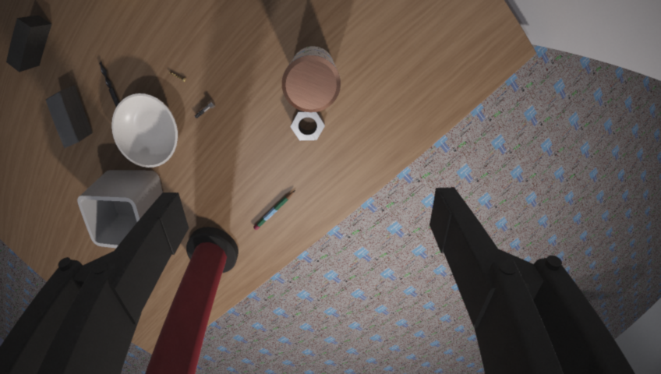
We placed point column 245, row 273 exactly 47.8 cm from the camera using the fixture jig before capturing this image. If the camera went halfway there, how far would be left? 23.9 cm
